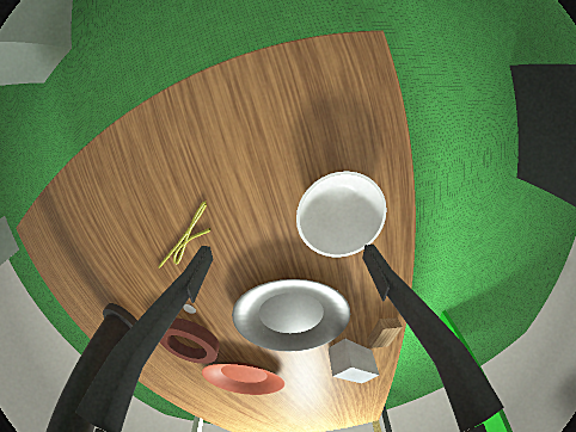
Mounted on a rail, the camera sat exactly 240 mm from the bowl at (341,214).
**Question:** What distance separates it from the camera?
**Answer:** 240 mm from the camera.

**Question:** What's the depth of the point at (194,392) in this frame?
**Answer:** It's 499 mm away.

